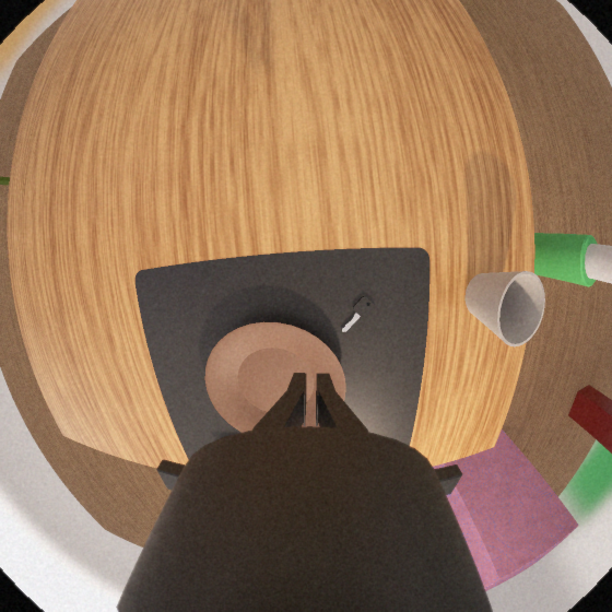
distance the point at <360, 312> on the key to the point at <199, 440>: 0.306m
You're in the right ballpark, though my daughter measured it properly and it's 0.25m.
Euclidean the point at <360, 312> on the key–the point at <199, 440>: 0.25m
